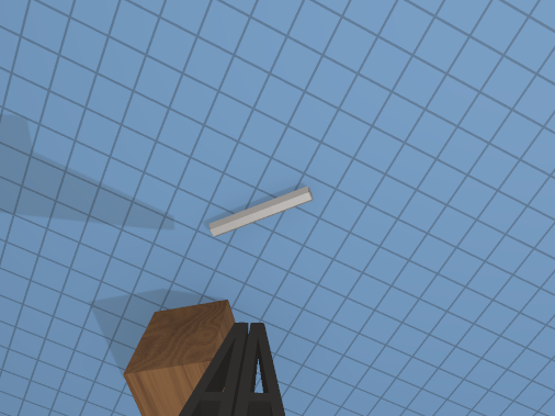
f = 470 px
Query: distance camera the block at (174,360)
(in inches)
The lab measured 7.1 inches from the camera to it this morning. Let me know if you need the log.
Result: That's given as 7.1 inches.
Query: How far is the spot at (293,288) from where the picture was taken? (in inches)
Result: 8.2 inches from the camera.
